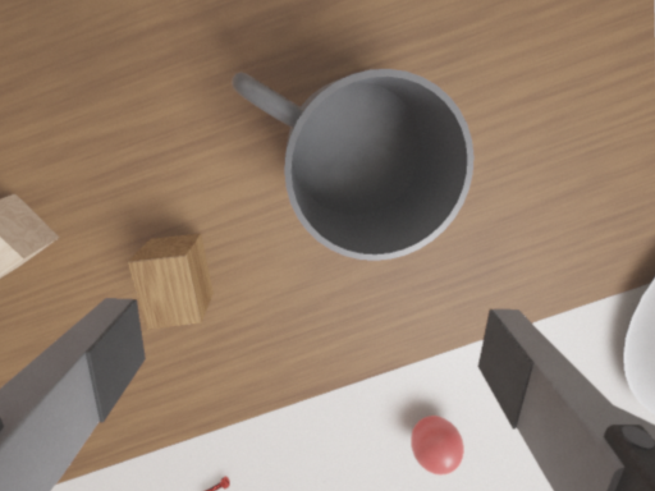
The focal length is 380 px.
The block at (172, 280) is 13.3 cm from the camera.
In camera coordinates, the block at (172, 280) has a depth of 13.3 cm.
